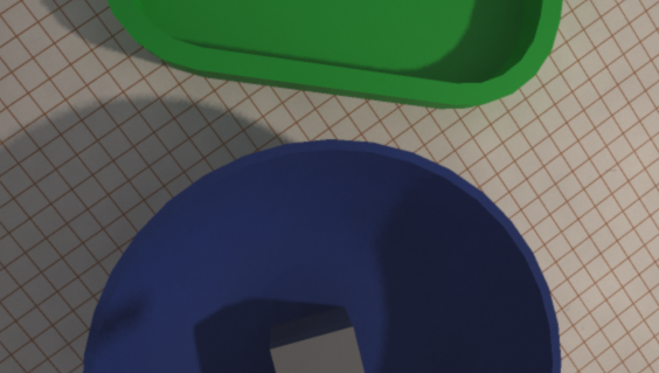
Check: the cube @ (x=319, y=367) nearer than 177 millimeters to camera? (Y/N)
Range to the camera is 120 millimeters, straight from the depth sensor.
Y

